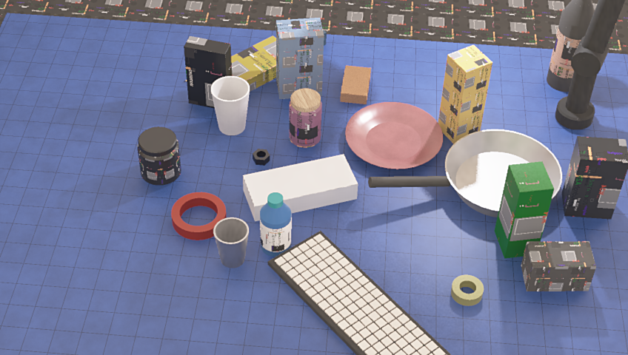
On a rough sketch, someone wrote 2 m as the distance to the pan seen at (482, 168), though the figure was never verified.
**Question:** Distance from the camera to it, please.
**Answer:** I'd say 2.23 m.

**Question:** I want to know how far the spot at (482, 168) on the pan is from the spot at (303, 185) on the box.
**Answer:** Somewhere around 0.39 m.

